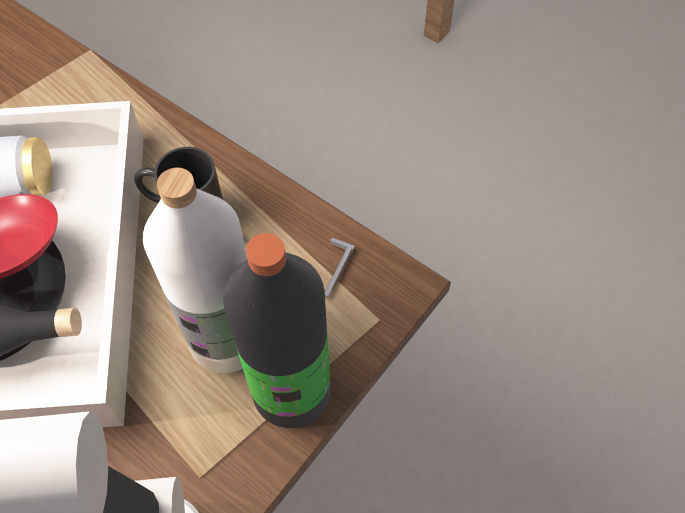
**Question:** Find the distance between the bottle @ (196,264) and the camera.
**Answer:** 0.685 m

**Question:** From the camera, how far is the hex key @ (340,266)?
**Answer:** 0.95 m

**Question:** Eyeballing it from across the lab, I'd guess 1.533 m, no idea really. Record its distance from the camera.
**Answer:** 0.95 m

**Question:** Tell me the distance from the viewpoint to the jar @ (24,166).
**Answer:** 0.95 m

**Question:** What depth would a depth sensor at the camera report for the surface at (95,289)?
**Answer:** 0.943 m

